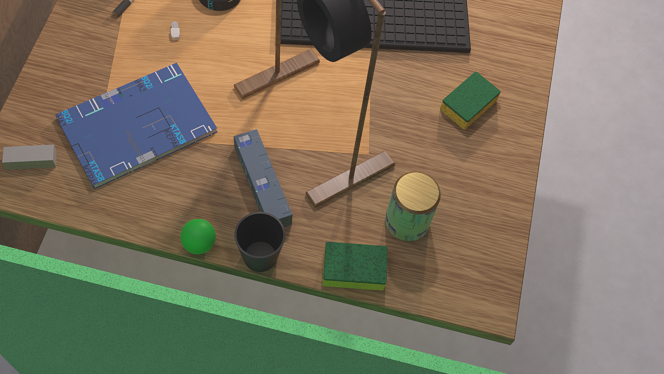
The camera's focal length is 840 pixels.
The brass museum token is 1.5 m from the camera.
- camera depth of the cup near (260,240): 1.35 m
